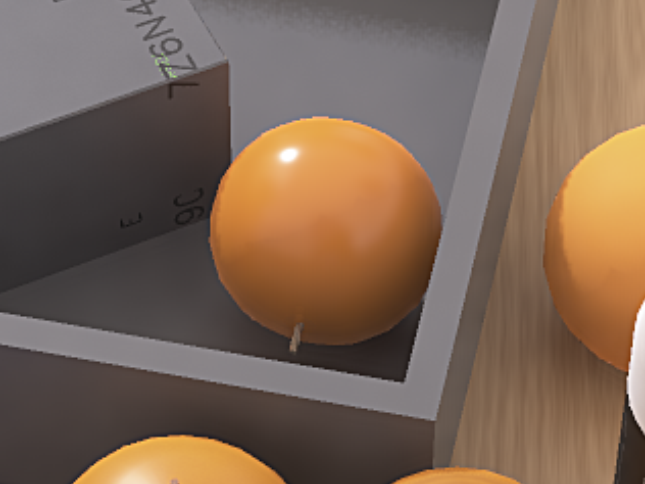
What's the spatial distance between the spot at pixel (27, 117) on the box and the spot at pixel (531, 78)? 181 millimeters
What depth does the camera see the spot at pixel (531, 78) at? 1098 millimeters
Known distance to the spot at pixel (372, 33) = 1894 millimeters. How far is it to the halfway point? 947 millimeters
